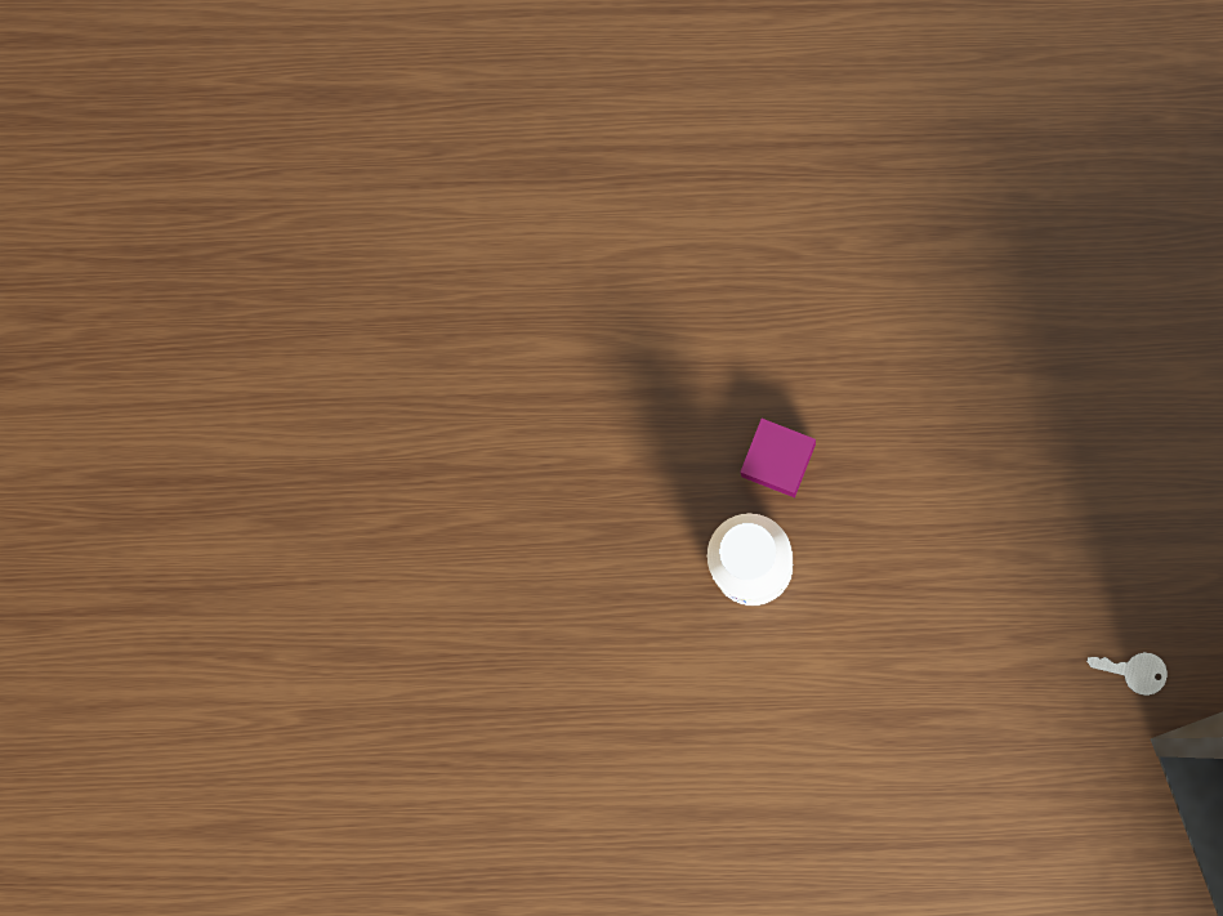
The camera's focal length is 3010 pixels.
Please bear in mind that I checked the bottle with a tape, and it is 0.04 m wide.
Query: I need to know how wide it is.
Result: 0.04 m, going by the figure you gave.
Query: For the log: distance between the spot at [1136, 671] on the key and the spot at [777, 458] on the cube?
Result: 0.21 m
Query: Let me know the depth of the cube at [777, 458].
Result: 1.5 m.
